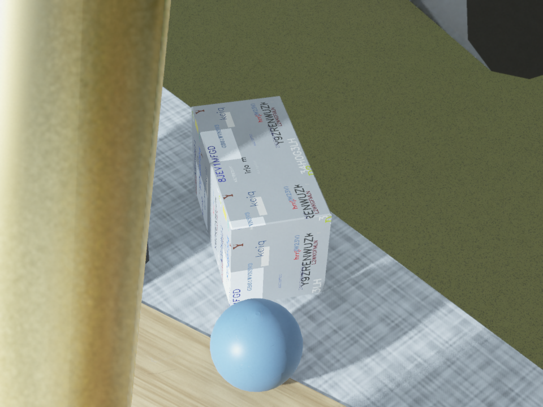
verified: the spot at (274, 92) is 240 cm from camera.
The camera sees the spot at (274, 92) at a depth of 240 cm.
